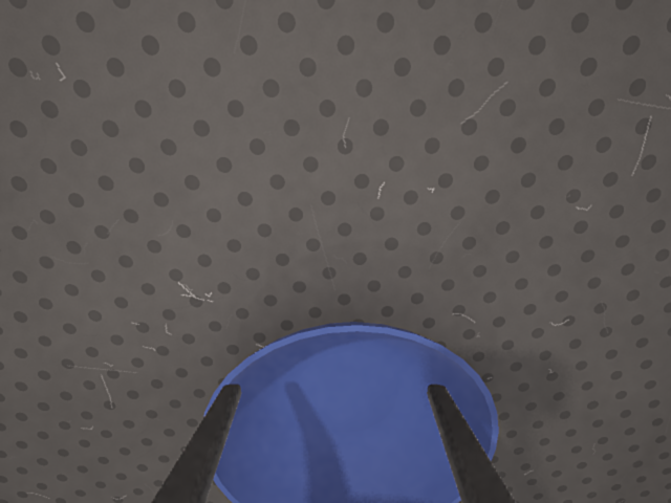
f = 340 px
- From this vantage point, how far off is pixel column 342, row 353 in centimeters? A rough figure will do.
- 19 centimeters
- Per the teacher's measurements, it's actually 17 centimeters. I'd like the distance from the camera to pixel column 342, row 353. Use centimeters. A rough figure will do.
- 17 centimeters
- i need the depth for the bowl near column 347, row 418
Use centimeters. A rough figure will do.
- 19 centimeters
